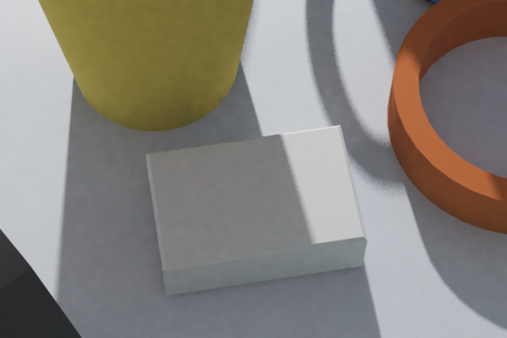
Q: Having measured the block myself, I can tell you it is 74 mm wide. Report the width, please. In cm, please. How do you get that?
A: True span ≈ 7.4 cm (from the question)
Answer: 7.4 cm
